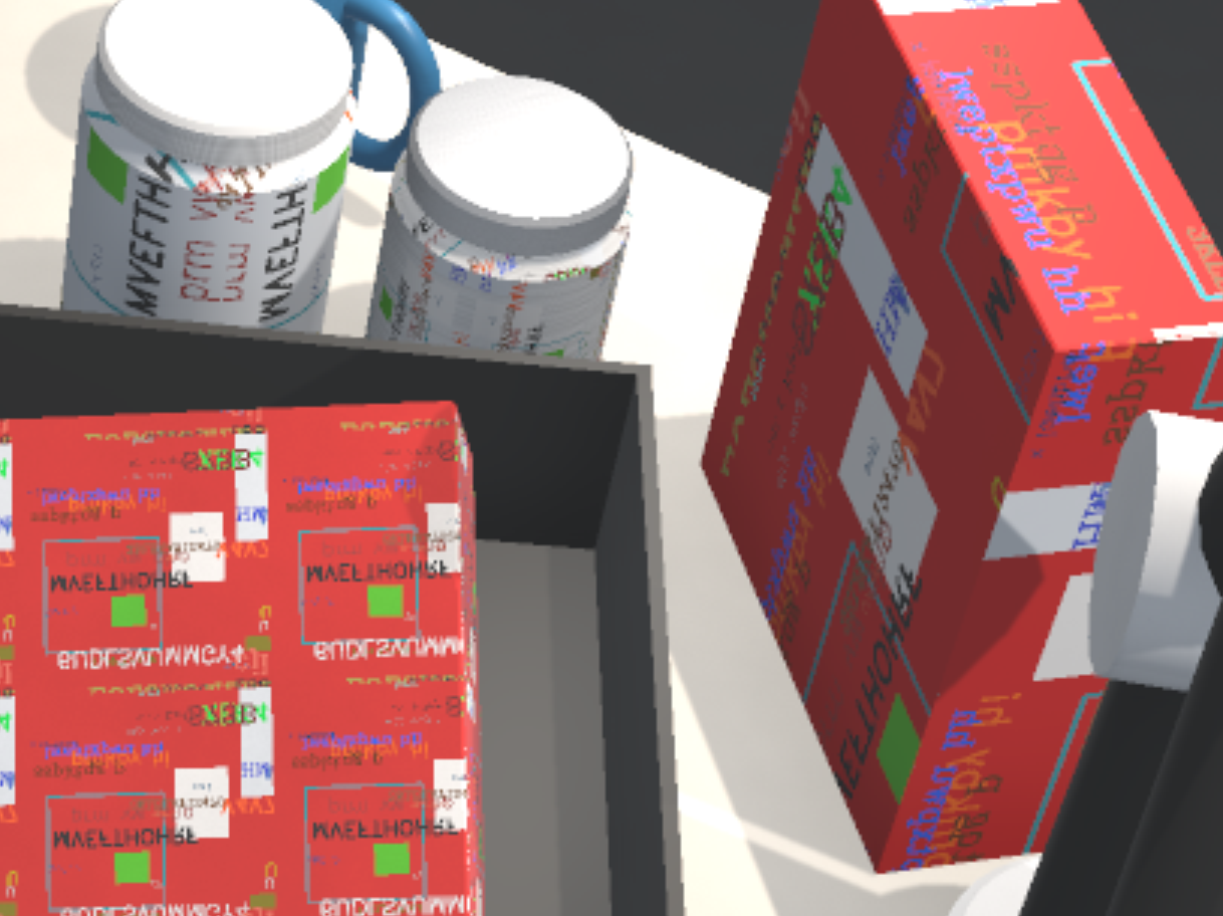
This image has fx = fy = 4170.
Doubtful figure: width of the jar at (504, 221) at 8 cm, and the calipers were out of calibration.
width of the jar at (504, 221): 7 cm
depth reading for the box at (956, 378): 107 cm
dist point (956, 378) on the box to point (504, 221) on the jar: 17 cm
